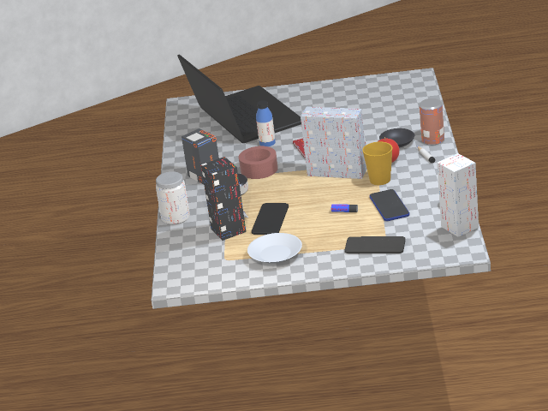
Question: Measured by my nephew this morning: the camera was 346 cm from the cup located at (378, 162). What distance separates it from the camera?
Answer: 346 cm

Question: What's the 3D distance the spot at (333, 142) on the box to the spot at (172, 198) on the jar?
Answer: 41 cm

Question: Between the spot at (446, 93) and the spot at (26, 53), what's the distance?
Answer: 155 cm

